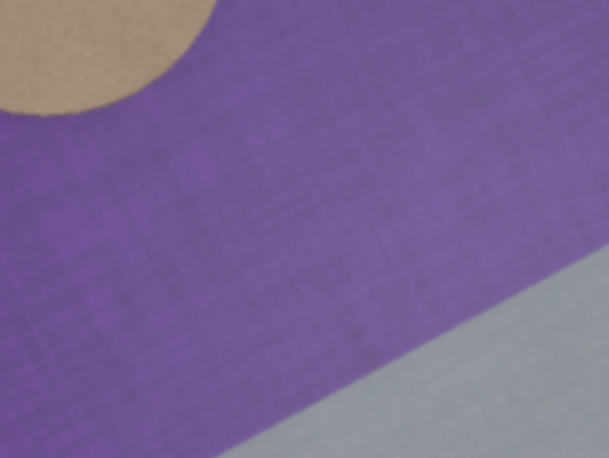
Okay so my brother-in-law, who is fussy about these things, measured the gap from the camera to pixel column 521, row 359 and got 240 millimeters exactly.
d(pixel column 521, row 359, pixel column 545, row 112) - 48 millimeters
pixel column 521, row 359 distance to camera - 240 millimeters
